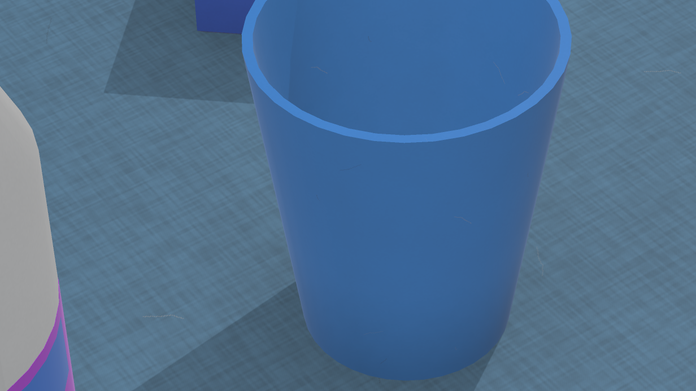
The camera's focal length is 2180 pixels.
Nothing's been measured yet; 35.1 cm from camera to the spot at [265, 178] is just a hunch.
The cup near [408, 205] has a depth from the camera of 57.7 cm.
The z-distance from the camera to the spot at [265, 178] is 70.4 cm.
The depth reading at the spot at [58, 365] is 45.3 cm.
